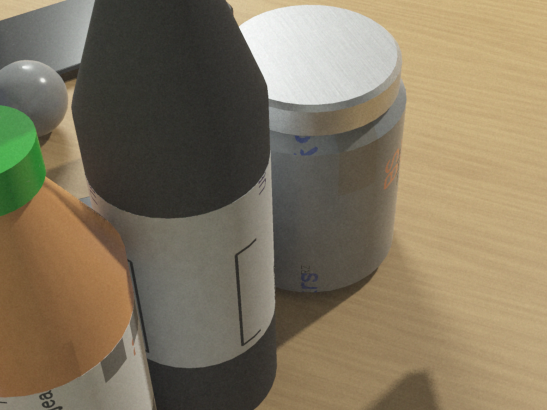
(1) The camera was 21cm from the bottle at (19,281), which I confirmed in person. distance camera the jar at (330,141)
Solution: 30.2cm.
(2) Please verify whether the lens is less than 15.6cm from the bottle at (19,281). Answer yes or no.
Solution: No
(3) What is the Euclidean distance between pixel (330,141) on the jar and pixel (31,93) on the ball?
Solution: It comes to 16.2cm.
